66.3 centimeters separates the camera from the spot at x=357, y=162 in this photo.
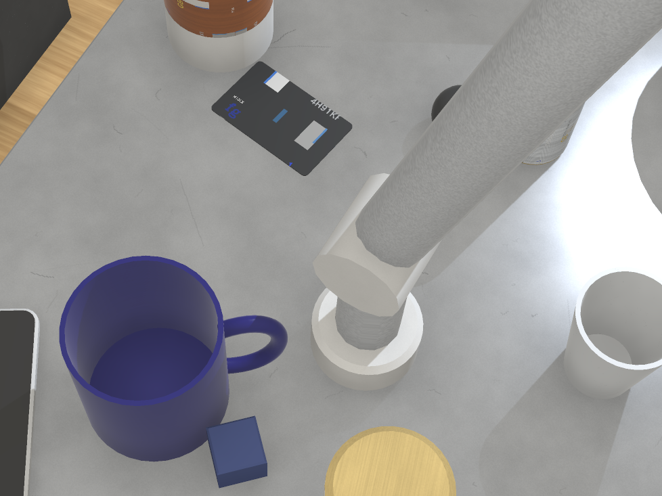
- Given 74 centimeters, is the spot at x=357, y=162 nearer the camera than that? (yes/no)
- Yes
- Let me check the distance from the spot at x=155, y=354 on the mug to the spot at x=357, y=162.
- 15.7 centimeters
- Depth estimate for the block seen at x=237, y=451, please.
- 56 centimeters
